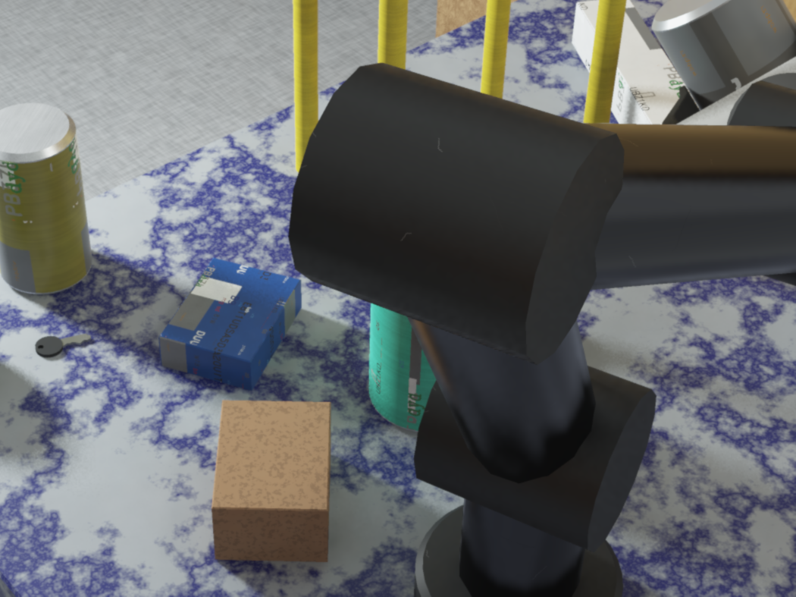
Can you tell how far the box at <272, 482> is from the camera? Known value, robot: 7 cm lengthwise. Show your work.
Actual size ≈ 7.0 cm (given)
Edge pixels: (269, 560), (273, 401)
Size in the image = √((273 − 269)² + (560 − 401)²) = 159 px
Focal length ≈ 1600 px
Distance = focal length × actual size ÷ size in the image = 1600 × 7.0 ÷ 159 = 70.4 cm
